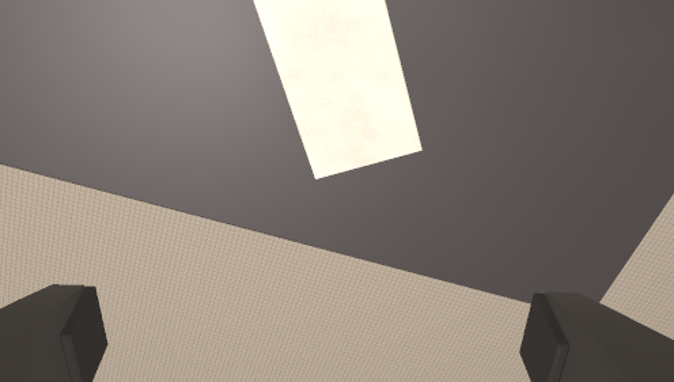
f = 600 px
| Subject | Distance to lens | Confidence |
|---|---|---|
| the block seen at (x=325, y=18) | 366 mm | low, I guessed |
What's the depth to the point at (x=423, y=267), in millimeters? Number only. 400
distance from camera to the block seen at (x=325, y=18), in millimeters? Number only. 246
